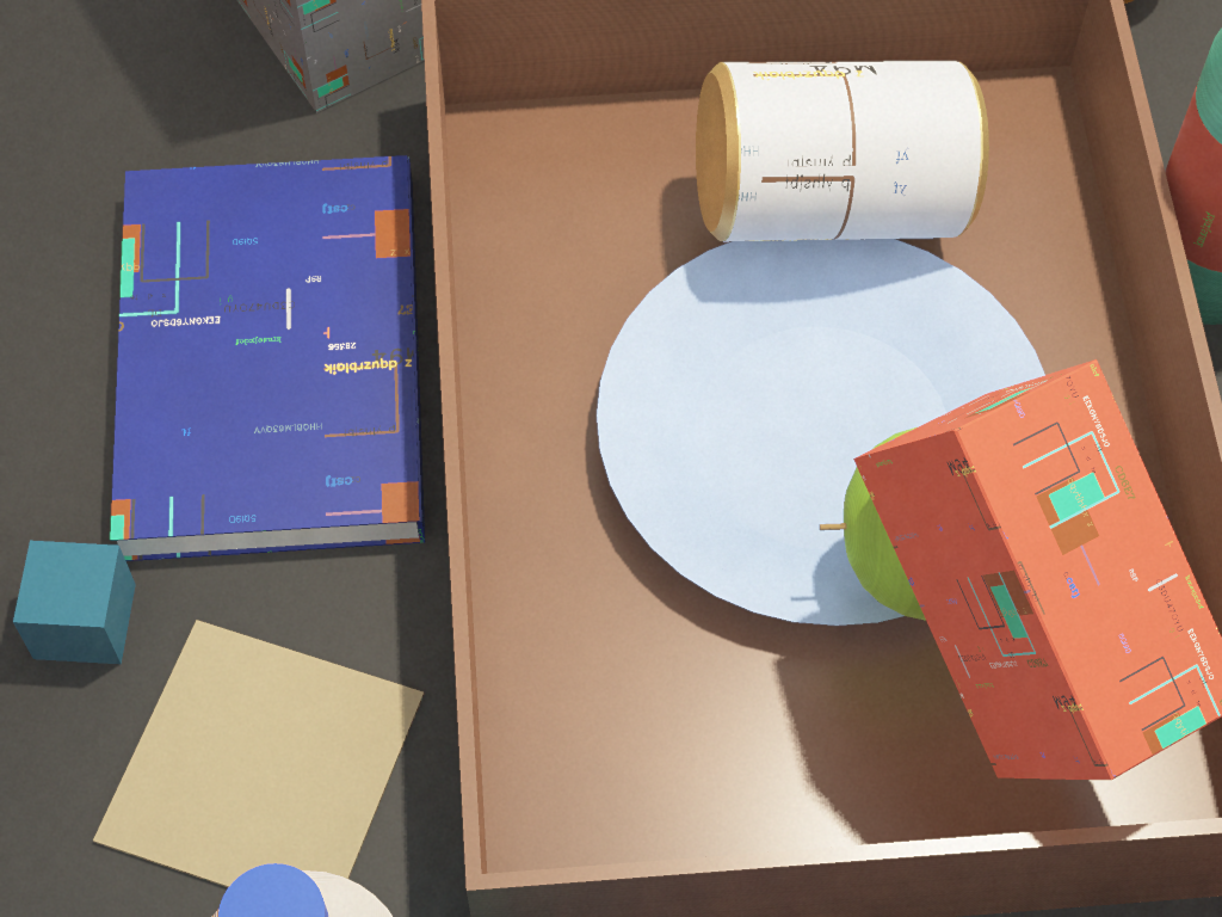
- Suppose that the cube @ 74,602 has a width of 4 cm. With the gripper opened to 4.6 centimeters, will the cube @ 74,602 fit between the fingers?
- yes
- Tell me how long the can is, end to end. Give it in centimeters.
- 11.1 centimeters
